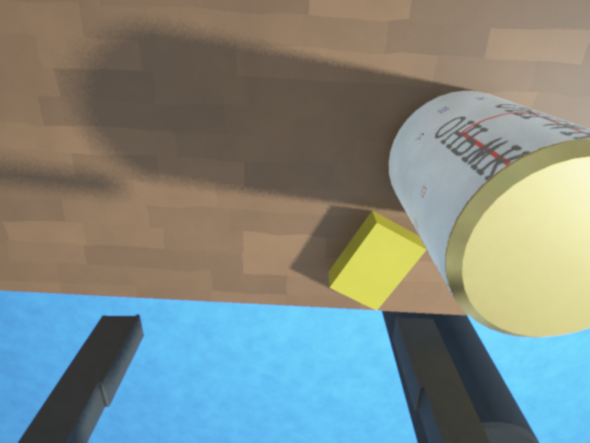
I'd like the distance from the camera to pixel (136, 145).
approximately 22.8cm

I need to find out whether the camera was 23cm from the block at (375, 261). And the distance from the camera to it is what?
approximately 23.8cm

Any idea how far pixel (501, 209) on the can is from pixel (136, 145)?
approximately 19.1cm

